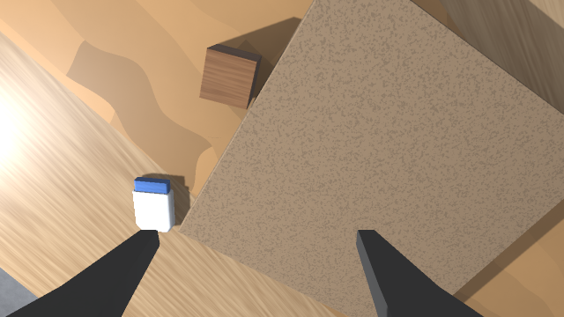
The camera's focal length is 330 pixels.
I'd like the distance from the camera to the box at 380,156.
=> Around 9.3 inches.
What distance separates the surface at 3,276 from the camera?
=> It's roughly 55.2 inches from the lens.
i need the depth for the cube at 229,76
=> It's 8.4 inches away.
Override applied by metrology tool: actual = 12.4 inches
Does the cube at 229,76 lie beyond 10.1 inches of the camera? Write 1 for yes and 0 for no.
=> 1
